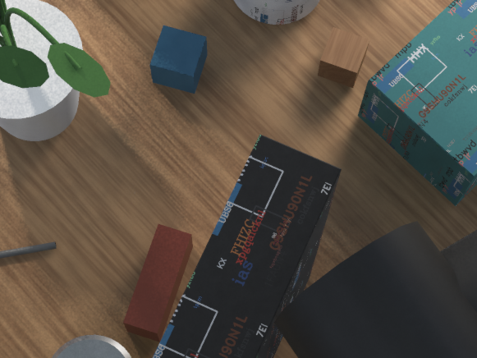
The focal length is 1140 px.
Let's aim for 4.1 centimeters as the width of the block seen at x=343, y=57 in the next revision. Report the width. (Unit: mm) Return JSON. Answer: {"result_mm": 34}
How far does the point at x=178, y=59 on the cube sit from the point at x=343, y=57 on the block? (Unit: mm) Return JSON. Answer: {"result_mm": 141}
